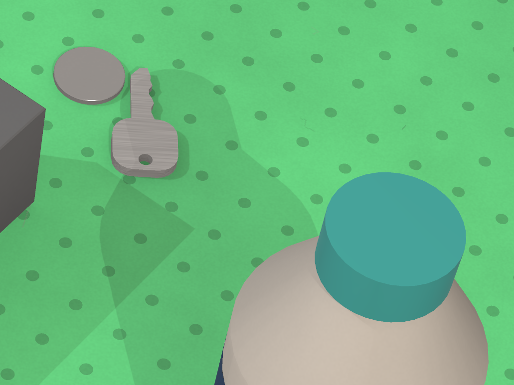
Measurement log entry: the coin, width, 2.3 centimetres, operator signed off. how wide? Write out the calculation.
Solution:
True size = 2.3 cm (your figure)
Answer: 2.3 cm
